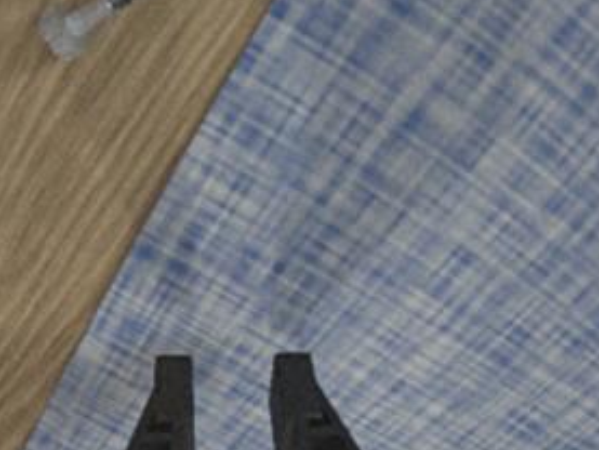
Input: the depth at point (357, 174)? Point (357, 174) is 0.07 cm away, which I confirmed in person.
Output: Roughly 13.6 cm. The 0.07 cm figure must have the wrong number or unit.
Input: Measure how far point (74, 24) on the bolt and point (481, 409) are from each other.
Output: 14.2 cm
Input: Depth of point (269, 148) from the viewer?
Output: 13.4 cm
